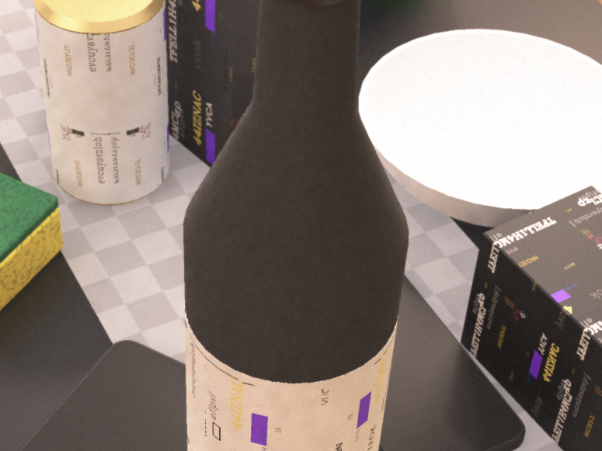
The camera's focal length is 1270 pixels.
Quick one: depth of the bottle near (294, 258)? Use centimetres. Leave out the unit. 39.3
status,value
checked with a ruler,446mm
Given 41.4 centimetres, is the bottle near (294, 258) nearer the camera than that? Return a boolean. false
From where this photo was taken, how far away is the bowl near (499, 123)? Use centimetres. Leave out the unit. 86.6
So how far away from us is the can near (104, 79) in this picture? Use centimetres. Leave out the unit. 72.5
